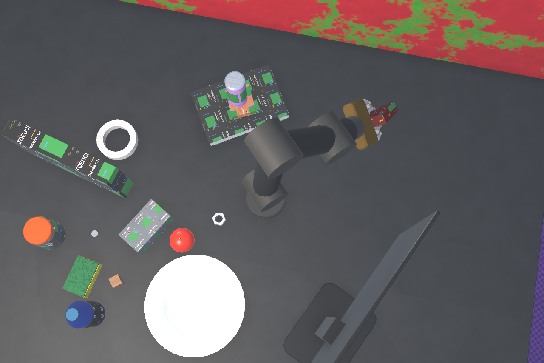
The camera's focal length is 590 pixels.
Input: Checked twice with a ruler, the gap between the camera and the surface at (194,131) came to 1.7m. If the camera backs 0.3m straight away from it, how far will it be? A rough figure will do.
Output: 2m
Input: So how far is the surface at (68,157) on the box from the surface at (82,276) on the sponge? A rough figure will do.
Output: about 0.3m
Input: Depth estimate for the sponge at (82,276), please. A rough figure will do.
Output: about 1.6m
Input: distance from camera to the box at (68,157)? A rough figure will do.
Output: about 1.5m
